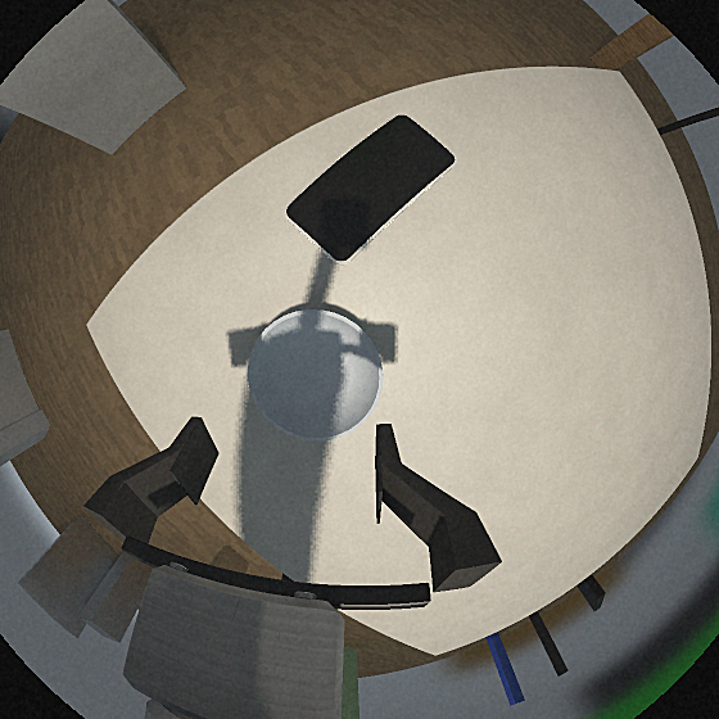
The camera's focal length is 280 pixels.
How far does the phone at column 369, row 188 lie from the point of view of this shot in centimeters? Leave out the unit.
19.1
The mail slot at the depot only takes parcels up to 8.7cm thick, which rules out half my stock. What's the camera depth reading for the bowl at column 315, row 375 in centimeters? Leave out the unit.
22.7
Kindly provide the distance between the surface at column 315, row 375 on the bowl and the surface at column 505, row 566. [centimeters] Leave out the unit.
41.2
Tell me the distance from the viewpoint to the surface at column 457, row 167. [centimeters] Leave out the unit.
19.5
